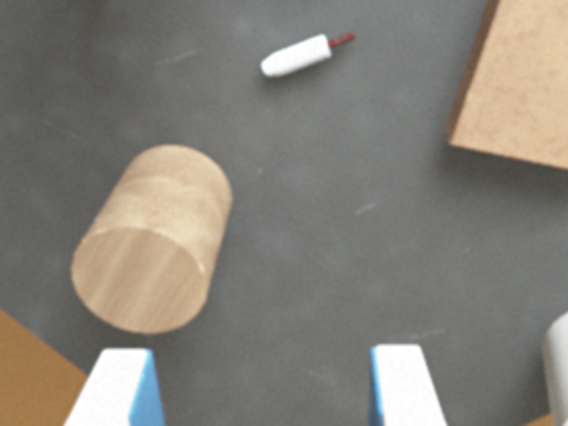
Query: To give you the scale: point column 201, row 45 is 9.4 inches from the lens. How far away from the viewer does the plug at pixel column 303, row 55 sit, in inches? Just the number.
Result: 9.1
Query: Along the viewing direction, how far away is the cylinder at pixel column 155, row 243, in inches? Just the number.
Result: 8.3
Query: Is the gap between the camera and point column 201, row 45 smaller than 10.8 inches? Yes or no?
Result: yes
